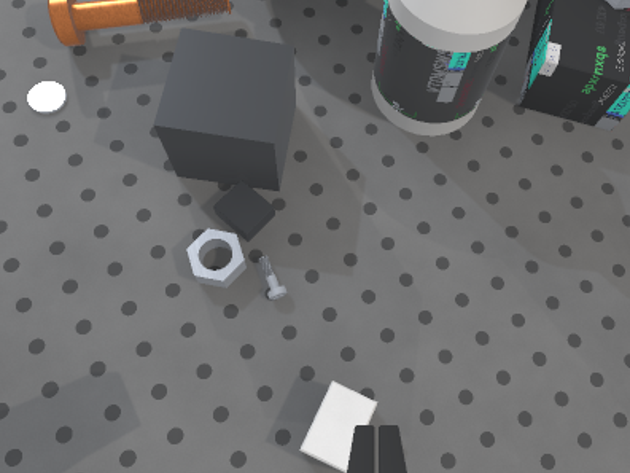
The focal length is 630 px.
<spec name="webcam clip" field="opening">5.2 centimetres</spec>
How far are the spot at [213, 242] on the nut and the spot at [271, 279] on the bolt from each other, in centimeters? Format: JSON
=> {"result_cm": 3.6}
